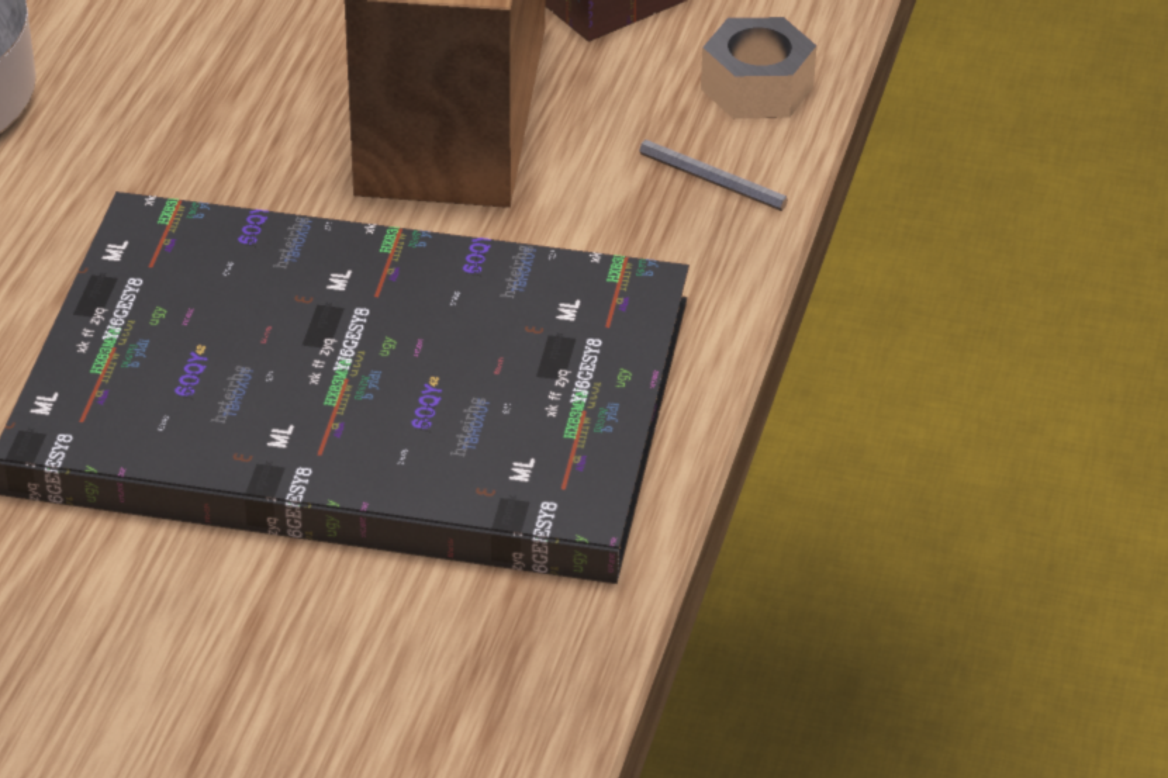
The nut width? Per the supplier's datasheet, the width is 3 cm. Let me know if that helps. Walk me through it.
Physical size ≈ 3.0 cm (your figure)
No estimate is needed, so the answer is 3.0 cm.
